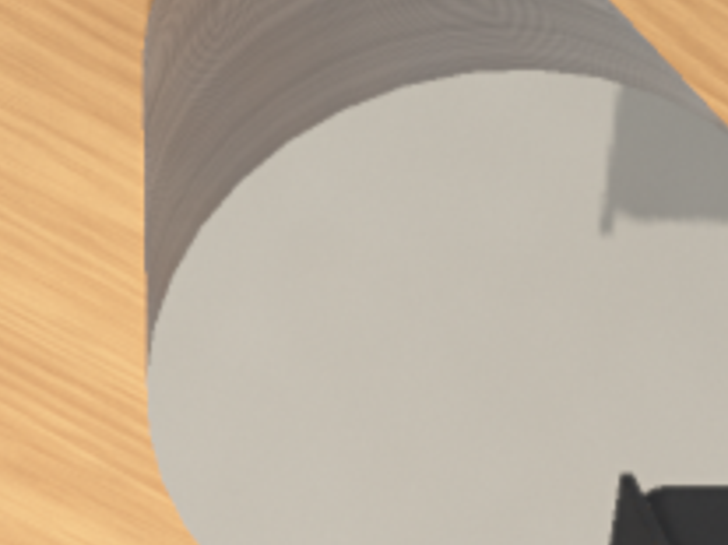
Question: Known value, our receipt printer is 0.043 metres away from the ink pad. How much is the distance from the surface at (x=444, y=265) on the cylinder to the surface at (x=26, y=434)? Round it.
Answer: 0.12 metres

